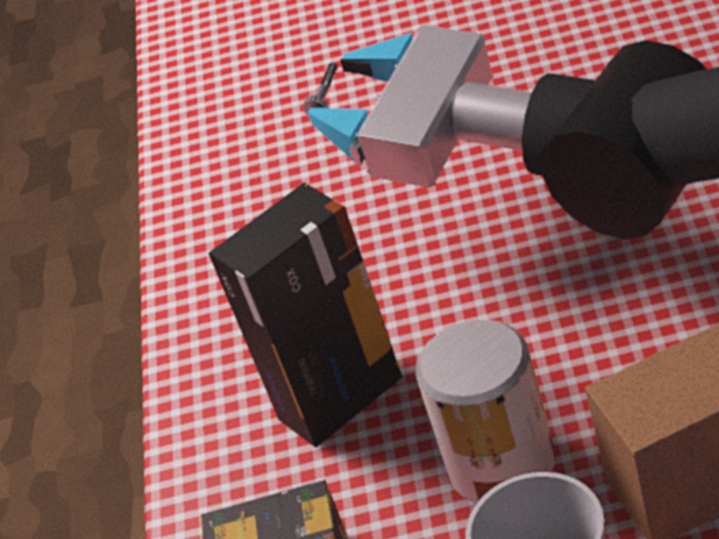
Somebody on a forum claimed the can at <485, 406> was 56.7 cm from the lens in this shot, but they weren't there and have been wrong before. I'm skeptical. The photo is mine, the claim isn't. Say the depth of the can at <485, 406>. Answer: Approx. 106.5 cm.
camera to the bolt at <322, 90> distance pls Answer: Approx. 127.8 cm.
